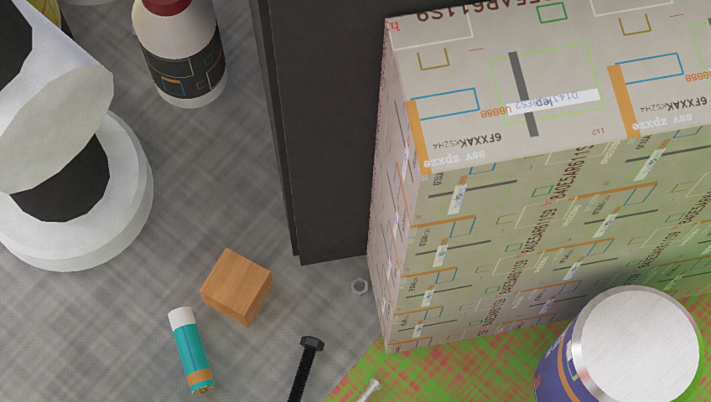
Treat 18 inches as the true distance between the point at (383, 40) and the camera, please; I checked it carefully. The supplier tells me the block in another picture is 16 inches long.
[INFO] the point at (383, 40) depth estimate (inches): 18
